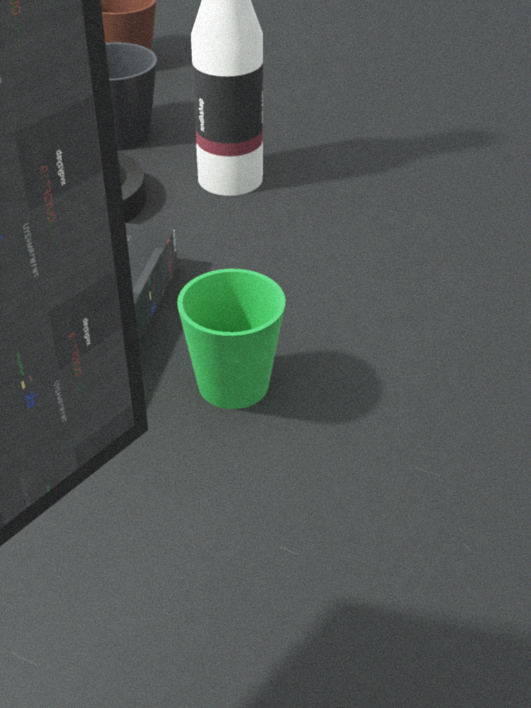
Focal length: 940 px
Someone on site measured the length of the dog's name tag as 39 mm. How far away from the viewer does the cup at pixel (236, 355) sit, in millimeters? roughly 610 mm
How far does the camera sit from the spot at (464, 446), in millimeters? roughly 628 mm
